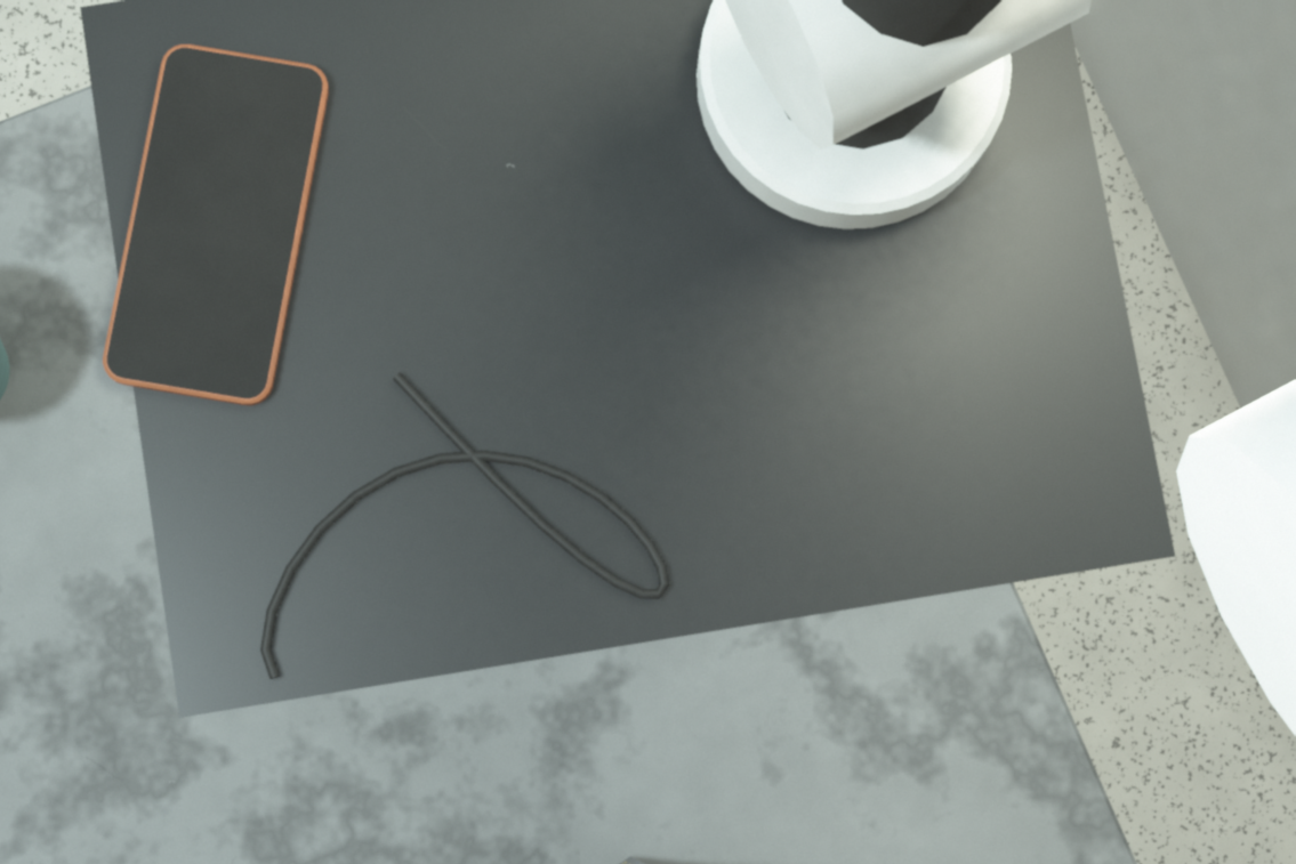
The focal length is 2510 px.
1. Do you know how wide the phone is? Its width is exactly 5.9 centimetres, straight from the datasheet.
5.9 centimetres
